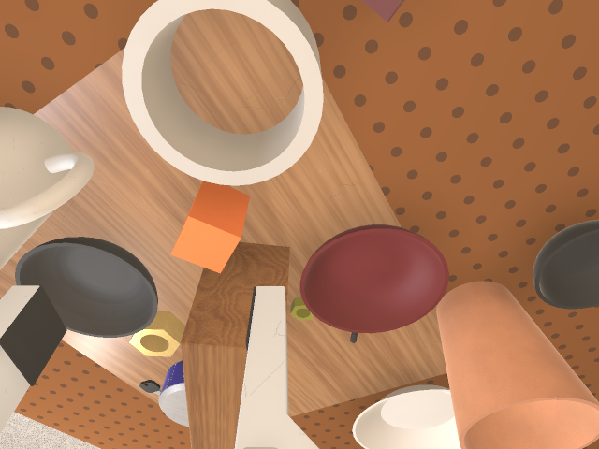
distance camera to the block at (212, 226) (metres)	0.23
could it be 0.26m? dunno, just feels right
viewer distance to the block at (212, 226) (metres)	0.23
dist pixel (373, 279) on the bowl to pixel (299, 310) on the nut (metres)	0.07
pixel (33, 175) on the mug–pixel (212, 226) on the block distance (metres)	0.1
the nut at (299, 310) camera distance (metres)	0.34
